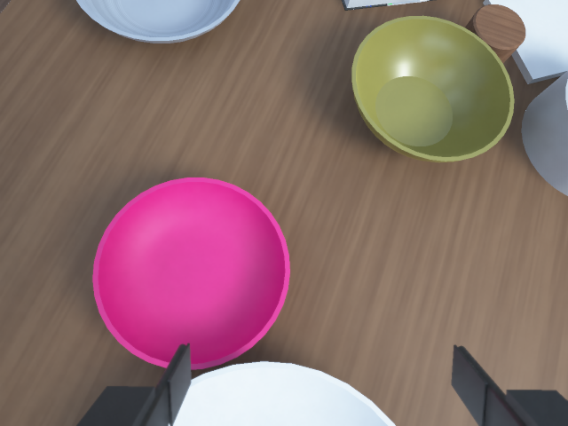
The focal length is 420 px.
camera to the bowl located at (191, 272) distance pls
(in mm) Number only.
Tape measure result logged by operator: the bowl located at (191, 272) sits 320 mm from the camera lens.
320
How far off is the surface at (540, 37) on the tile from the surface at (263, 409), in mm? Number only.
435
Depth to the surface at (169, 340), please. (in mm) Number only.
296
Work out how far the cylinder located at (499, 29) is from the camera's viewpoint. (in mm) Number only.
371
